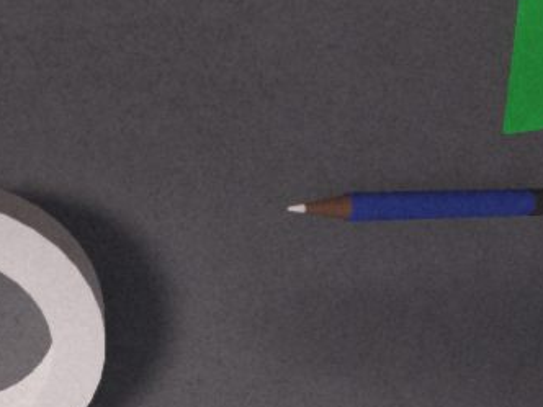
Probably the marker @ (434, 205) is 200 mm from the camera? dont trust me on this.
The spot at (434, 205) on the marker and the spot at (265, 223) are 70 mm apart.
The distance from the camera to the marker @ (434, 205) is 225 mm.
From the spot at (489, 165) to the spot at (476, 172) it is 6 mm.
